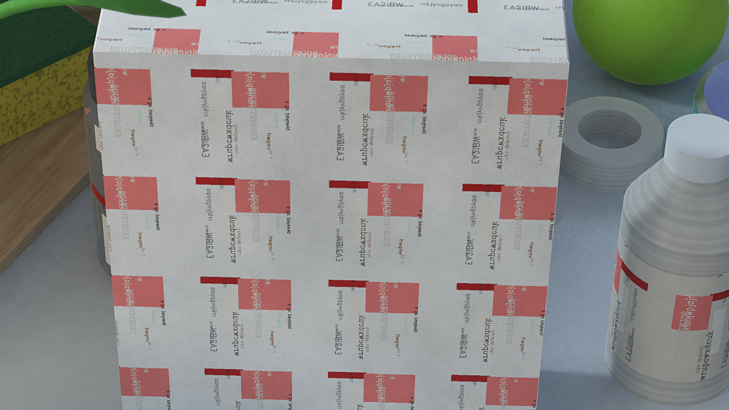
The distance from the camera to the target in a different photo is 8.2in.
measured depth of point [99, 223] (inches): 37.8
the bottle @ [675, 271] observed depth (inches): 34.4
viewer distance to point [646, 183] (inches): 34.6
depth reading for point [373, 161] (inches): 31
